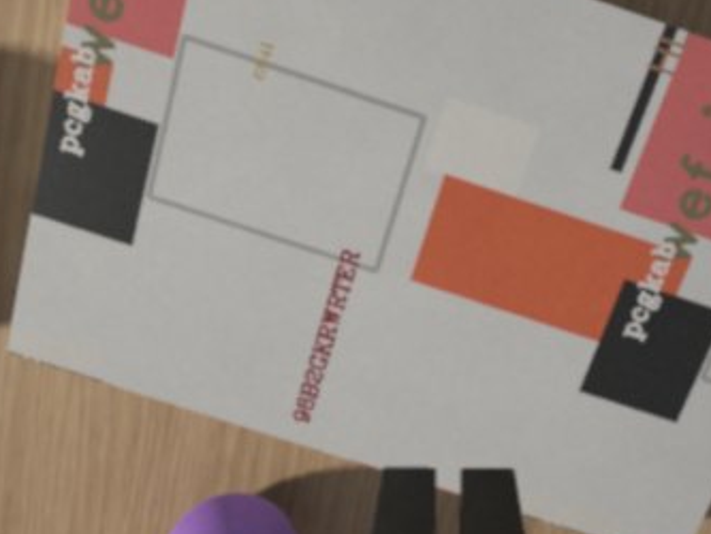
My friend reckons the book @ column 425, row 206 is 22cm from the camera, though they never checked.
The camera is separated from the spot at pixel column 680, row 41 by 17.9cm.
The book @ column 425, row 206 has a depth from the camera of 20.1cm.
